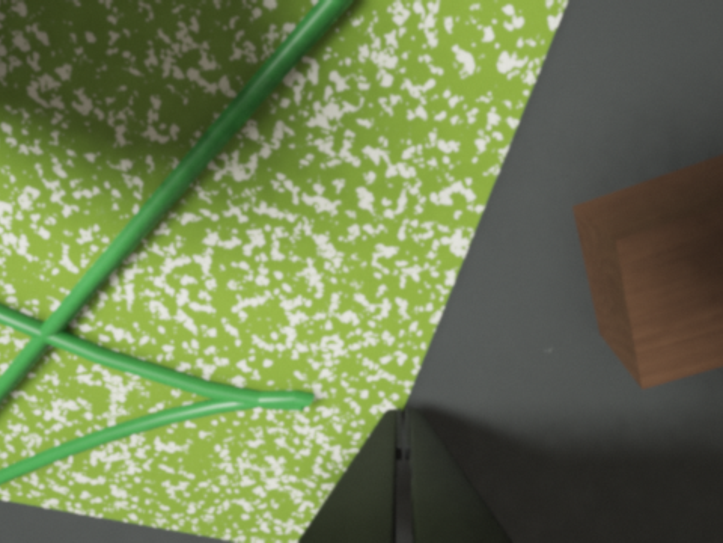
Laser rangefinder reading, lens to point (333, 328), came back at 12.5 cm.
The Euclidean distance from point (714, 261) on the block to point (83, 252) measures 14.5 cm.
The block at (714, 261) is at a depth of 8.6 cm.
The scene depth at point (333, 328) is 12.5 cm.
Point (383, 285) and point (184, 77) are 6.5 cm apart.
